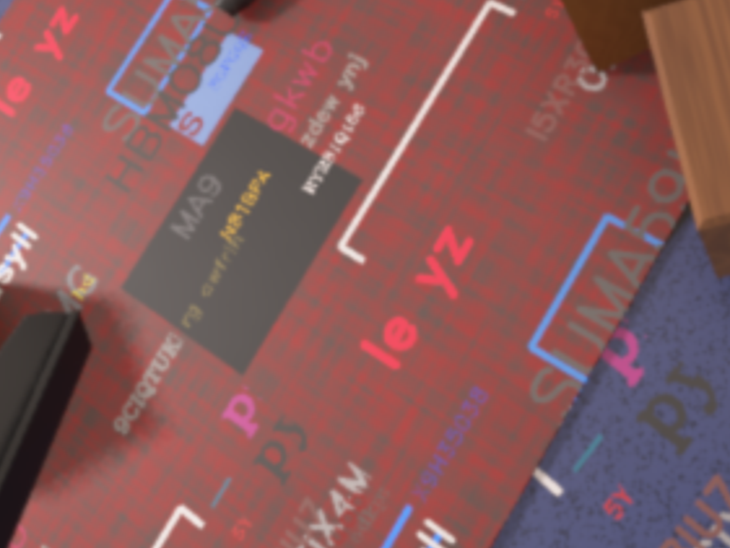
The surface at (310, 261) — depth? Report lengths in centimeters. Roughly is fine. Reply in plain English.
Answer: It's roughly 27 cm from the lens.
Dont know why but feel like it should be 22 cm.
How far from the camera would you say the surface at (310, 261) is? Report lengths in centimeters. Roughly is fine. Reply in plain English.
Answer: Maybe 27 cm.
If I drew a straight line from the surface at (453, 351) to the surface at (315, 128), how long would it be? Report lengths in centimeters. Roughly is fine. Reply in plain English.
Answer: Looks like 8 cm.
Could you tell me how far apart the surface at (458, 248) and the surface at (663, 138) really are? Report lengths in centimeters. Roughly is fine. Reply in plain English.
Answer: It's about 6 cm.
